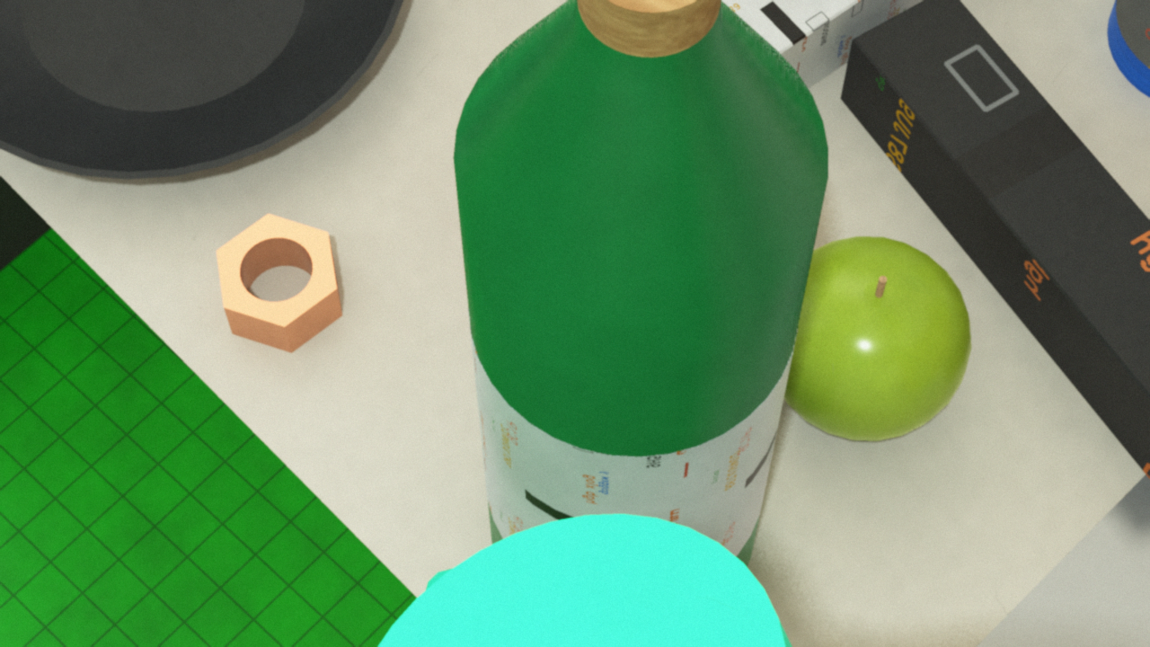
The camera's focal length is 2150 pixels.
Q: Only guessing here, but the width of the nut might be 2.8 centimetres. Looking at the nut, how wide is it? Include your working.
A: Distance ~ 72.9 cm
Endpoints: (222, 292), (335, 274)
Apparent size = sqrt((335 - 222)**2 + (292 - 274)**2) = 114 px
True size = distance * apparent size / focal length = 72.9 * 114 / 2150 = 3.9 cm
